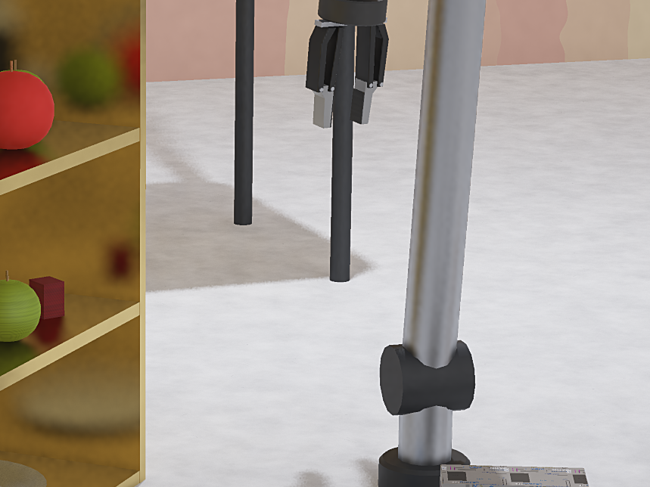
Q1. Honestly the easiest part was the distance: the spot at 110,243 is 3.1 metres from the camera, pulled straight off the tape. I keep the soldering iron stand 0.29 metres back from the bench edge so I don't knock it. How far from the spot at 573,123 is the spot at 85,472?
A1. 2.95 metres

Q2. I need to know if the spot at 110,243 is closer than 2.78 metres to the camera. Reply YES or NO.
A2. NO

